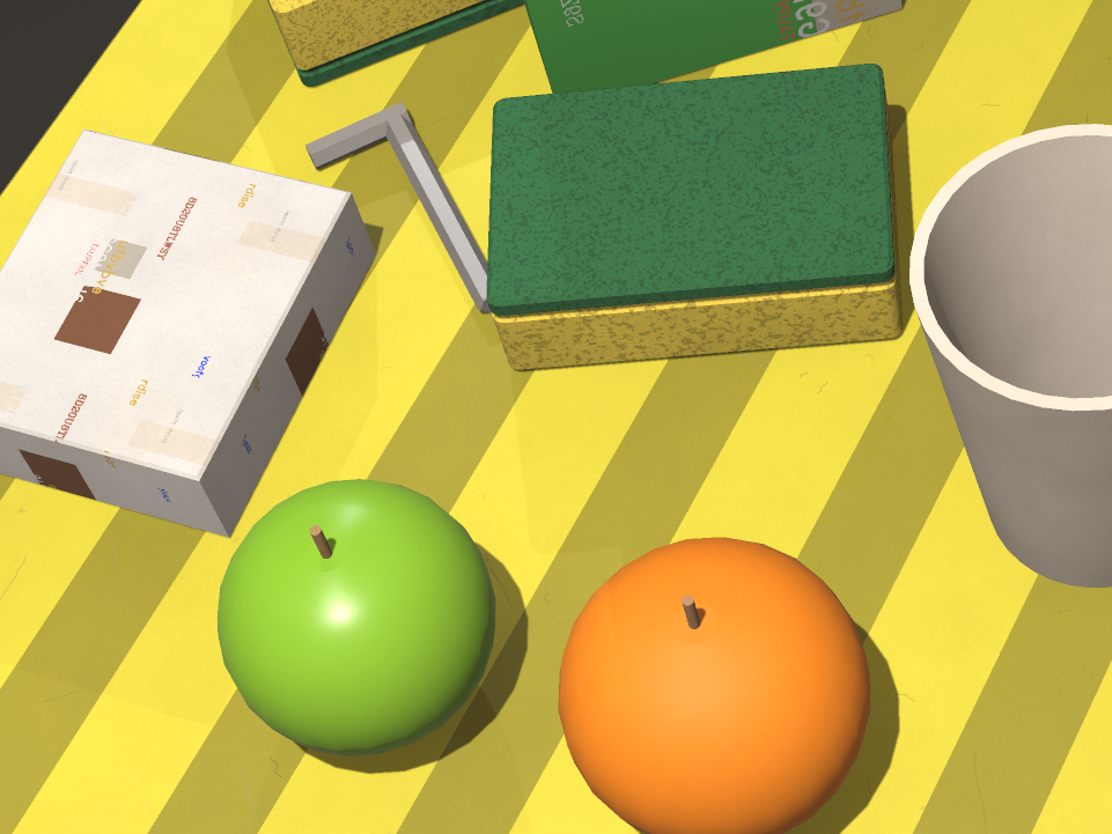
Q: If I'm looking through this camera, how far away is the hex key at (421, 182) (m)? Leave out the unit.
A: 0.759
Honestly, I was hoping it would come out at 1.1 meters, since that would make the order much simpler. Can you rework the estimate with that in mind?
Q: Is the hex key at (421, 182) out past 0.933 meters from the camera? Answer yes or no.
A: No
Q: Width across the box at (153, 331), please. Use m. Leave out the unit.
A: 0.081
